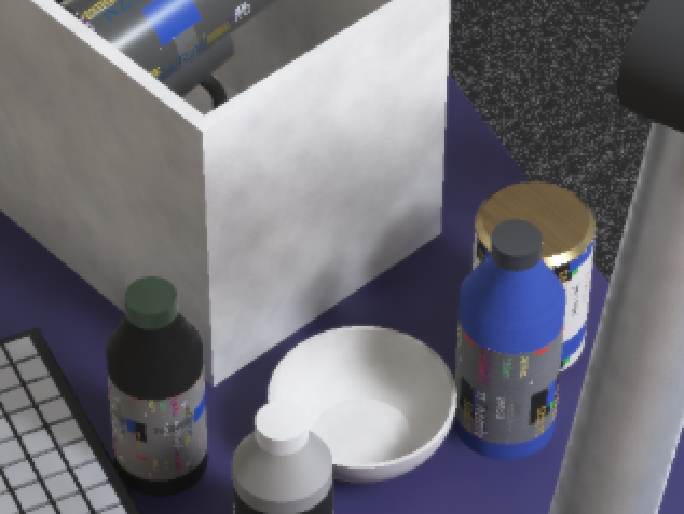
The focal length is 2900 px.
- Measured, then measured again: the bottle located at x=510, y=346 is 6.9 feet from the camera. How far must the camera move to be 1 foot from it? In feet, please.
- 5.9 feet
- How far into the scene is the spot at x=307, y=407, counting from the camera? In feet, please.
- about 7.3 feet
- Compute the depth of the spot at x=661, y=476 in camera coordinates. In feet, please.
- about 5.5 feet
